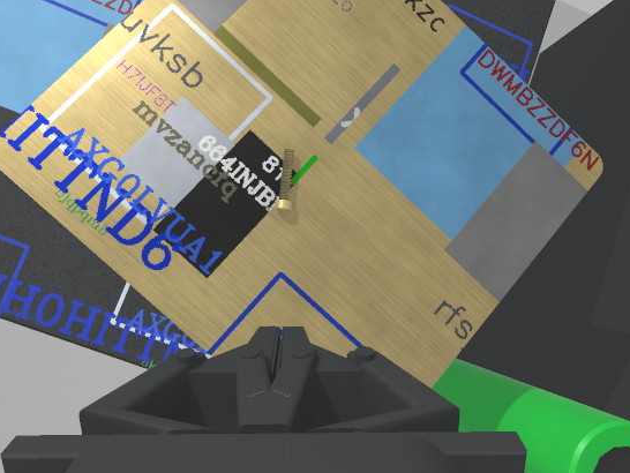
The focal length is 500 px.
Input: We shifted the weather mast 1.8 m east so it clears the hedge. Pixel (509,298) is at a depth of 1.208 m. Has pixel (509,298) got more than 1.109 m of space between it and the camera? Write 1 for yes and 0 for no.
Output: 1
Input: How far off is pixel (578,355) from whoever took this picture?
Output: 0.914 m
